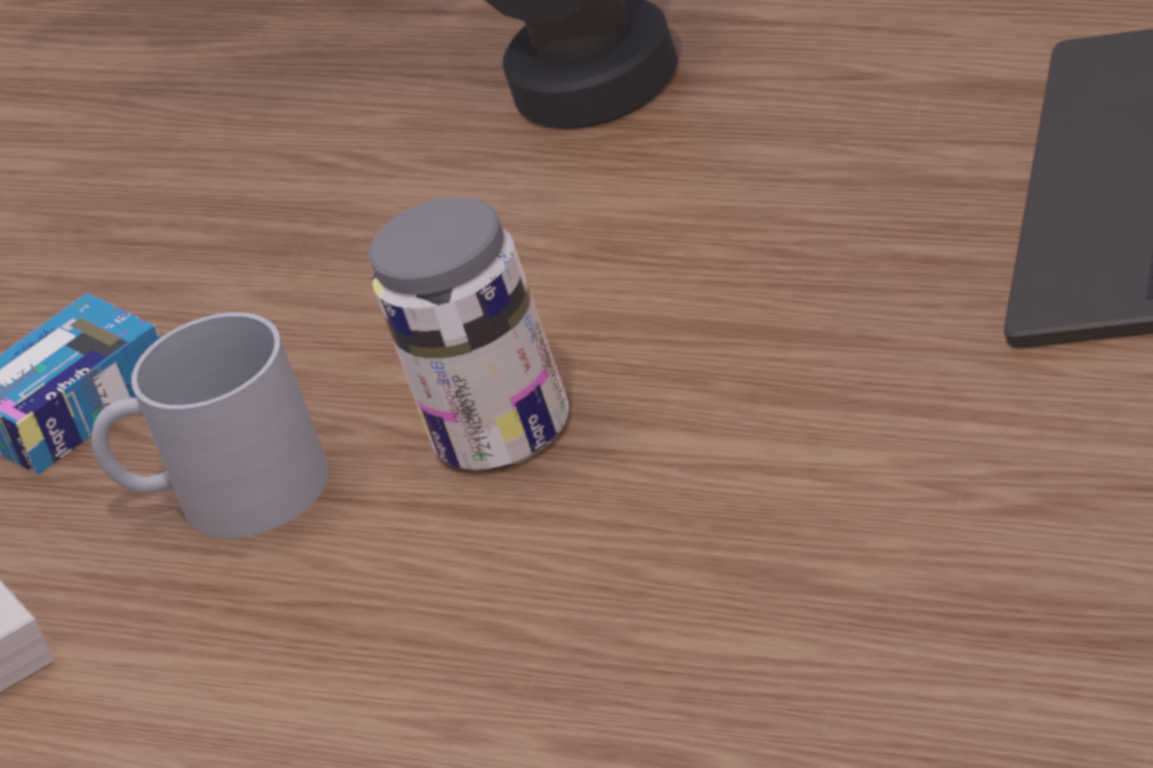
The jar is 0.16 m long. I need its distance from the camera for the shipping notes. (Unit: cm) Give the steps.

Actual span ≈ 16.0 cm (given)
Edges: (421, 203), (515, 462)
Apparent span = sqrt((515 - 421)^2 + (462 - 203)^2) = 276 px
Focal length ≈ 4700 px
Depth = focal length * actual span / apparent span = 4700 * 16.0 / 276 = 272.5 cm
